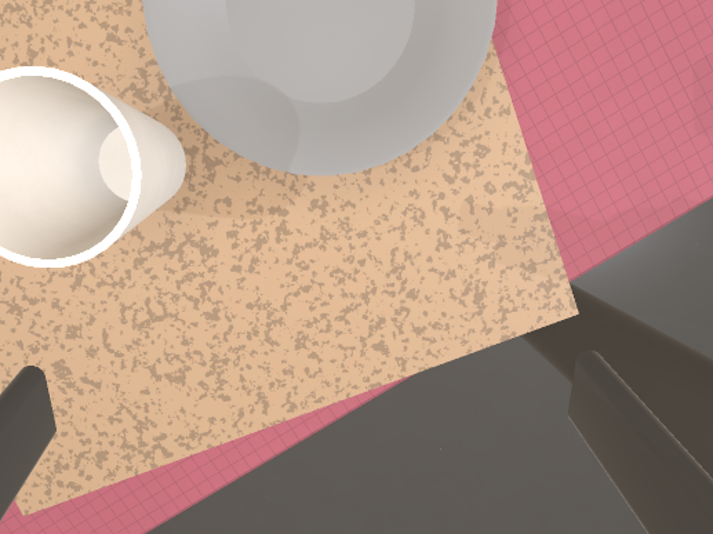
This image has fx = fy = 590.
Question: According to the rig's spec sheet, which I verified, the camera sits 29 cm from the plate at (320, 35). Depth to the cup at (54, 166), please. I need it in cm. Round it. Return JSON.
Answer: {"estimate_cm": 25}

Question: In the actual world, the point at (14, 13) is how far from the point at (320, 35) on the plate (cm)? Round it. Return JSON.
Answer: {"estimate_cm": 15}

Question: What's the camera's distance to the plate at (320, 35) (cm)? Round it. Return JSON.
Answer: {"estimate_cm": 29}

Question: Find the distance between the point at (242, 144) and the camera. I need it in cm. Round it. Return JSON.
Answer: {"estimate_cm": 28}

